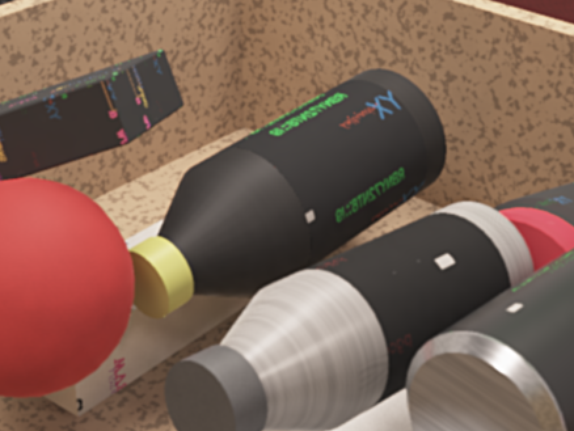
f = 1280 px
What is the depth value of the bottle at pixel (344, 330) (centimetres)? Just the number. 38.9
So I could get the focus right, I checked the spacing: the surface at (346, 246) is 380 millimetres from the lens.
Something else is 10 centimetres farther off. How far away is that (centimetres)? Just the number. 48
